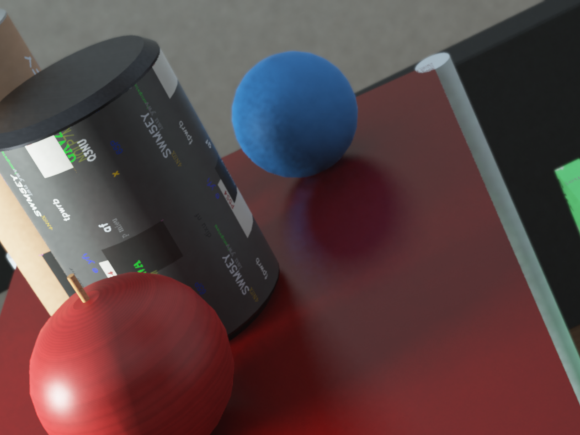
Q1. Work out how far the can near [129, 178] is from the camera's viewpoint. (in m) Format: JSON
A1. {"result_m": 0.422}

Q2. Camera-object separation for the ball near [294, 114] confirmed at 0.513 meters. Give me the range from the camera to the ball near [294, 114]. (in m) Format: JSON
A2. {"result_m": 0.513}

